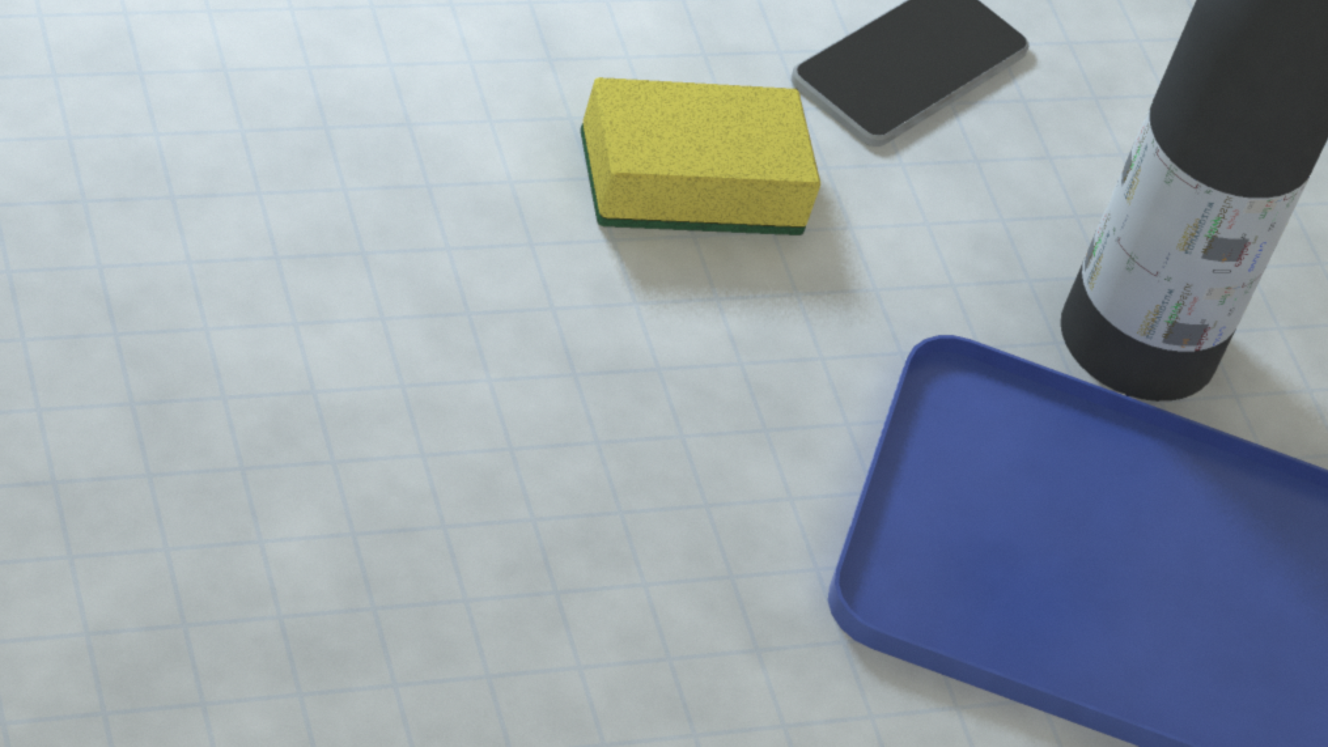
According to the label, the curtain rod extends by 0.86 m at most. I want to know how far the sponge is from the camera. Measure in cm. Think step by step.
Real span ≈ 12.1 cm
Edges: (584, 151), (815, 161)
Span in pixels = sqrt((815 - 584)^2 + (161 - 151)^2) = 231 px
Focal length ≈ 3780 px
Depth = focal length * real span / span in pixels = 3780 * 12.1 / 231 = 198.0 cm
